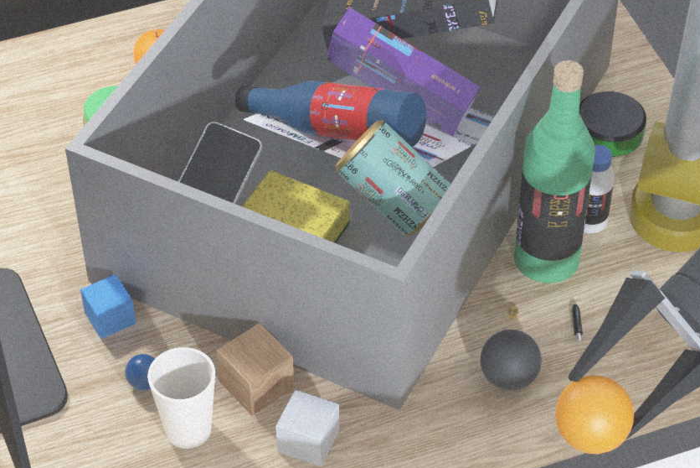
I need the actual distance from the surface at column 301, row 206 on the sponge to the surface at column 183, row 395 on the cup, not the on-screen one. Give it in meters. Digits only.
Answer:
0.3
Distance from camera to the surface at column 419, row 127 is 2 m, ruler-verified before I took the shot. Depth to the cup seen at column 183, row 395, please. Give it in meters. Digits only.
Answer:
1.9
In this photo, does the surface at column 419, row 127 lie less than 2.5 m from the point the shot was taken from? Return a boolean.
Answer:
true
